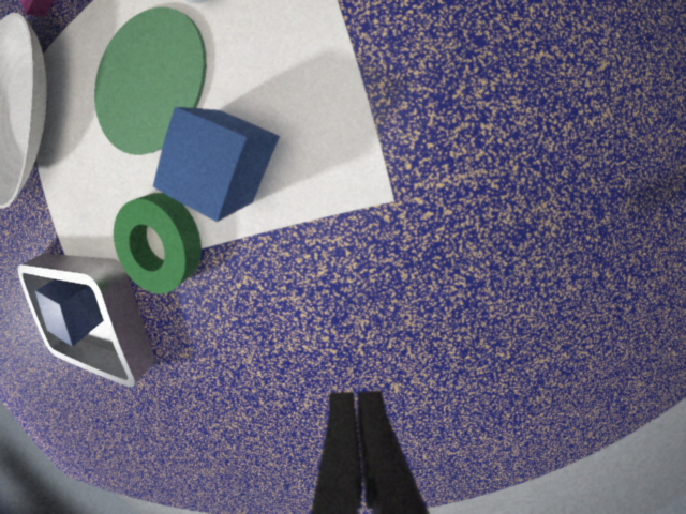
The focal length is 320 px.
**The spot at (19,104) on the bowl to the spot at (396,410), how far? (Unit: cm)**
43.9

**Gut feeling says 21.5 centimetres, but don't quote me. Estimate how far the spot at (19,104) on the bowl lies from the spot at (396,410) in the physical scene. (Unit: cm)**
43.9

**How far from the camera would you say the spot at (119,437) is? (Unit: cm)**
33.9

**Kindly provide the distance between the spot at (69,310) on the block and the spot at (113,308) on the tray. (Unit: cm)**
5.2

